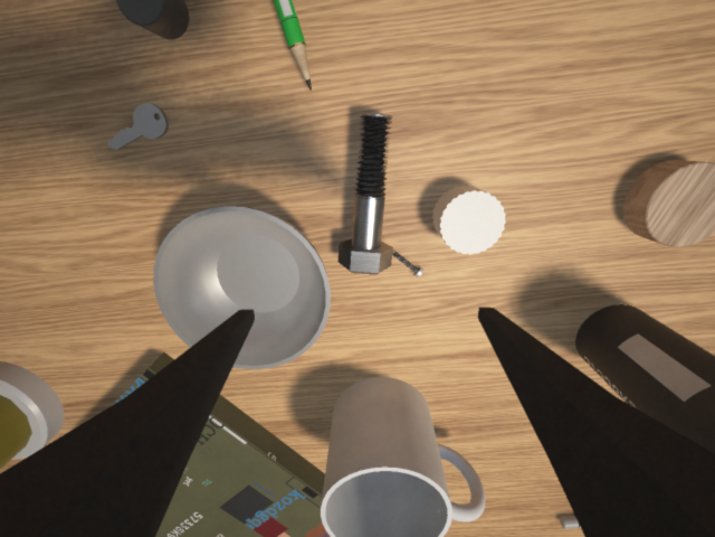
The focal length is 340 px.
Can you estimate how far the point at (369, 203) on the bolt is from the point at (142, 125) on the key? approx. 15.2 cm
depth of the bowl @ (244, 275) approx. 24.9 cm
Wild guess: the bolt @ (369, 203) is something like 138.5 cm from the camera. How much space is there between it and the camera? approx. 20.8 cm
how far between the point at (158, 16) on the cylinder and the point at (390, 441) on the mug approx. 27.4 cm
